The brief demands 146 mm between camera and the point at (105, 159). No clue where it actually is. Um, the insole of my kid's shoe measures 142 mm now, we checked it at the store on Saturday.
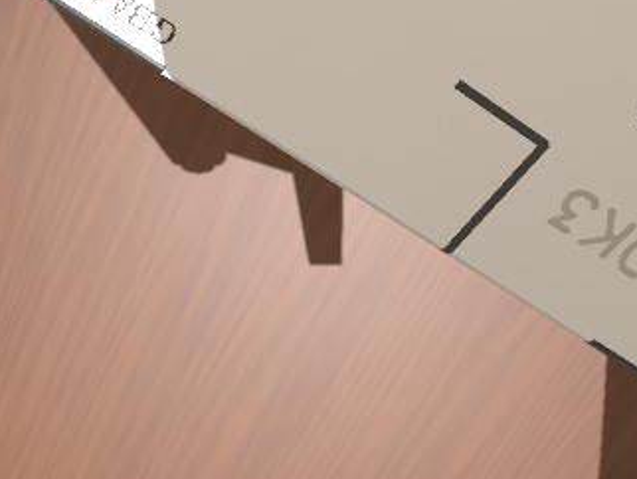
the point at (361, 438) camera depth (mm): 201
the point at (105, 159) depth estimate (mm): 172
